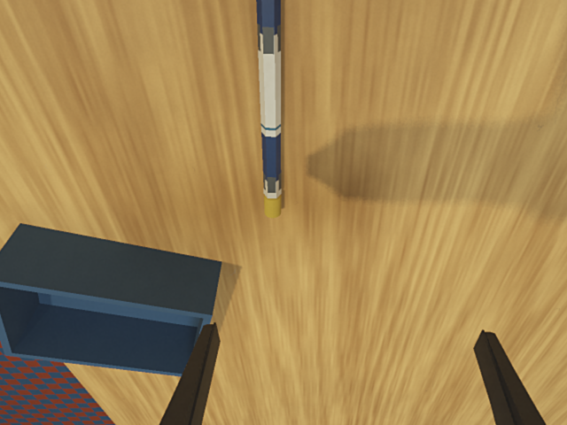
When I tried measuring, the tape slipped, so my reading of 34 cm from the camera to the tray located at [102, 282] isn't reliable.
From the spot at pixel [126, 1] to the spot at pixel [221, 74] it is 4 cm.
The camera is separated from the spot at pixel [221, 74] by 17 cm.
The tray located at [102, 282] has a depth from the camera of 22 cm.
